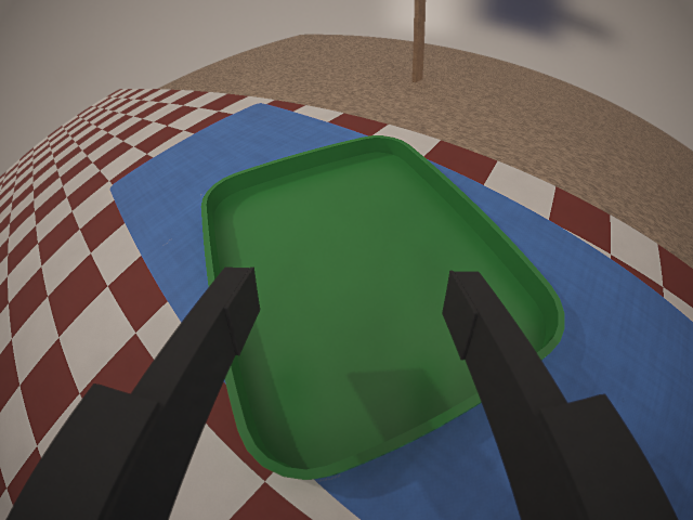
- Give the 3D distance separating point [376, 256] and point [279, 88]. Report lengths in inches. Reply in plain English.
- As the crow flies, point [376, 256] to point [279, 88] is 108.9 inches.
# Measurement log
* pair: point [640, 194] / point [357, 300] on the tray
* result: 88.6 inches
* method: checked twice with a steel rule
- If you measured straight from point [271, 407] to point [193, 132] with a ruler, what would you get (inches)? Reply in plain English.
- In the real scene, point [271, 407] and point [193, 132] are separated by 13.4 inches, point to point.
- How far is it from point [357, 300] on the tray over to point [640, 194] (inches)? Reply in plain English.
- Taking depth into account, point [357, 300] on the tray and point [640, 194] are 88.6 inches apart.
